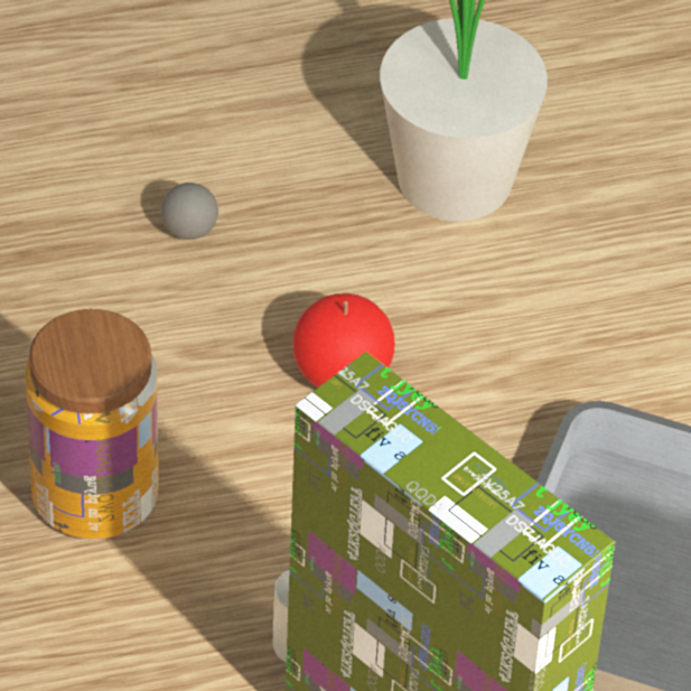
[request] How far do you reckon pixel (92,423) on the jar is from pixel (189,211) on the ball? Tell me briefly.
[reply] About 28 cm.
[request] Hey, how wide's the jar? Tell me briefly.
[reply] 8 cm
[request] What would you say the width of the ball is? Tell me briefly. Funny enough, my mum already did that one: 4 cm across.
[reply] That's given as 4 cm.
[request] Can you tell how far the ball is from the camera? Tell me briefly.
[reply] That's 253 cm.
